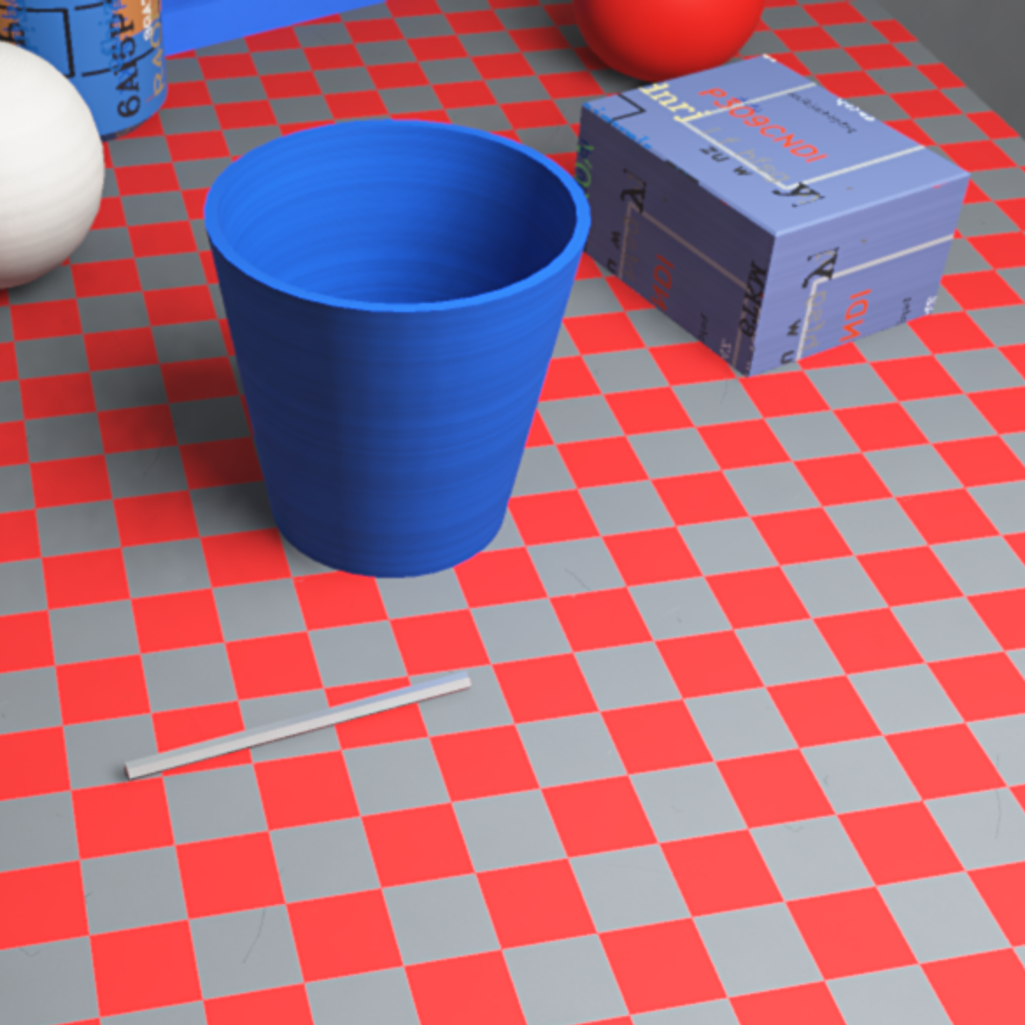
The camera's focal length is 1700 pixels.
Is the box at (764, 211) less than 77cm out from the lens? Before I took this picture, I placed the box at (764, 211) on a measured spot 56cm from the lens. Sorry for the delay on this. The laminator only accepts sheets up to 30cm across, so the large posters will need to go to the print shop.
yes
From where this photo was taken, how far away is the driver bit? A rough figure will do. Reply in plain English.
That's 46cm.
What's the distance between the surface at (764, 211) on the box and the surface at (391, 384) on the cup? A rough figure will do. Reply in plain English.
Straight line: 18cm.
